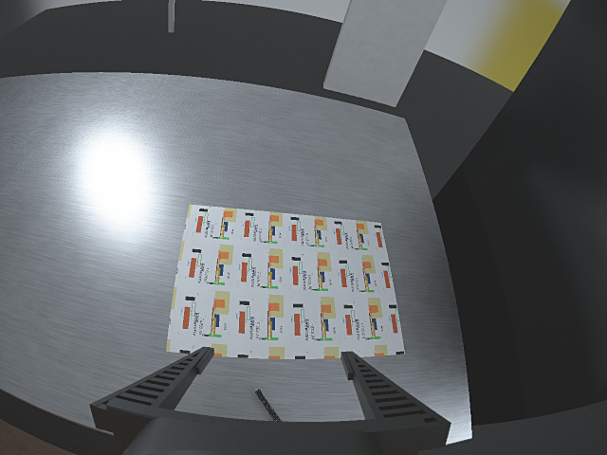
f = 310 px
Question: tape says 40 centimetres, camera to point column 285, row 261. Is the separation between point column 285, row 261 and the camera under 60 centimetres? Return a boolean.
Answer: True

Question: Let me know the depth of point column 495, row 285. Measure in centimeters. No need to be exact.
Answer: 61 centimetres

